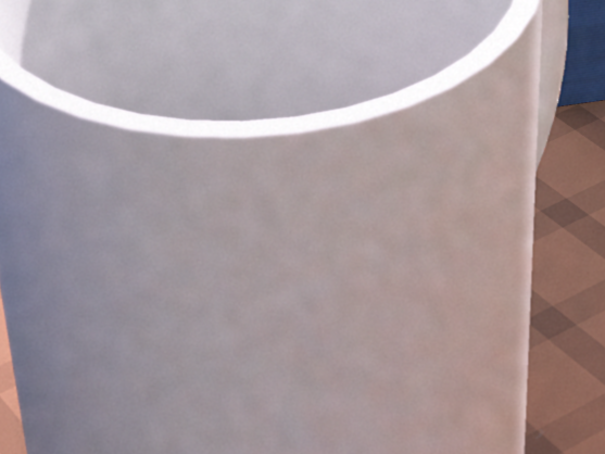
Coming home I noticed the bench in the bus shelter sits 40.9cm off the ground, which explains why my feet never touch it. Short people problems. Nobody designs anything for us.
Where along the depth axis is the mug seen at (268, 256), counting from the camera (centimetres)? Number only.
24.5
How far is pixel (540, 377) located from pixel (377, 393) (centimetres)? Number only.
9
